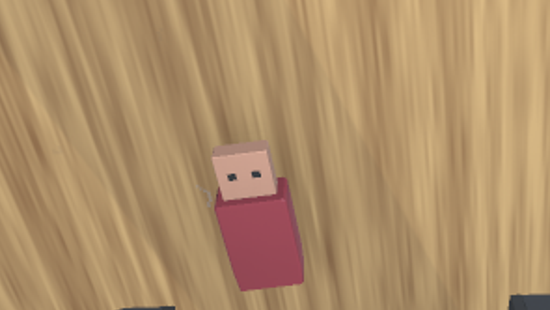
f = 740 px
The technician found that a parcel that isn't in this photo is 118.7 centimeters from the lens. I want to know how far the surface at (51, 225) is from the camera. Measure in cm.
18.3
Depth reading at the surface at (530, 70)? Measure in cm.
15.1
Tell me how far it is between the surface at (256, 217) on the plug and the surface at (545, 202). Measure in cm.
6.8
